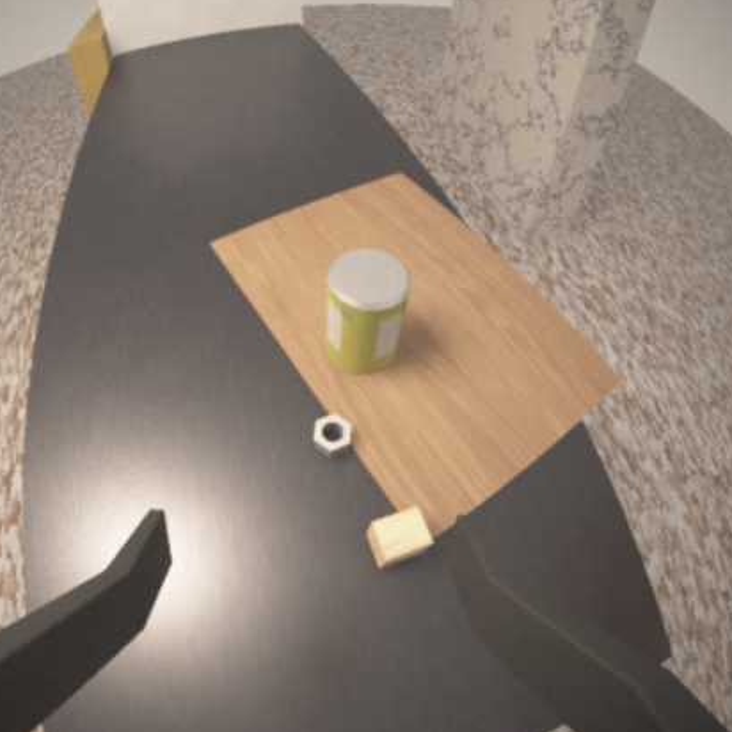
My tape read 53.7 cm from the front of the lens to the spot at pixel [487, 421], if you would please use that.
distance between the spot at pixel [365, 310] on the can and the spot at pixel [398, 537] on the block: 22.1 cm.
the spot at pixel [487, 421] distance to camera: 53.7 cm.
